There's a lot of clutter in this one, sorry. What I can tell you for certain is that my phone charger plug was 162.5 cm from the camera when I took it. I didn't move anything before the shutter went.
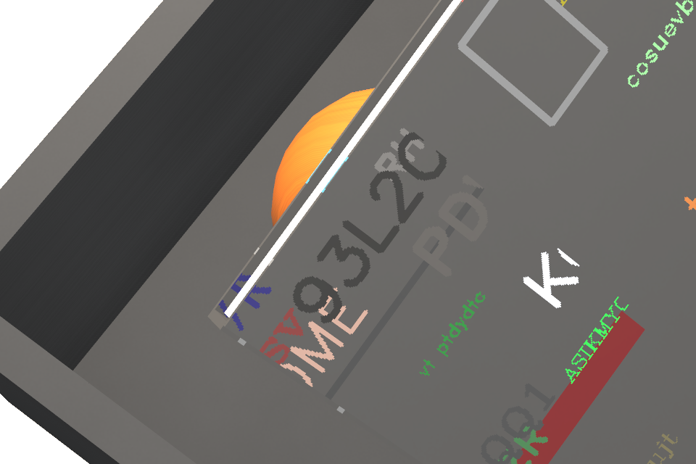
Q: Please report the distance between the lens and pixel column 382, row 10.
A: 53.2 cm
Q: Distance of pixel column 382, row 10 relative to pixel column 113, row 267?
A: 14.1 cm
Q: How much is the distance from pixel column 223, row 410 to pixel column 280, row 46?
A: 11.8 cm
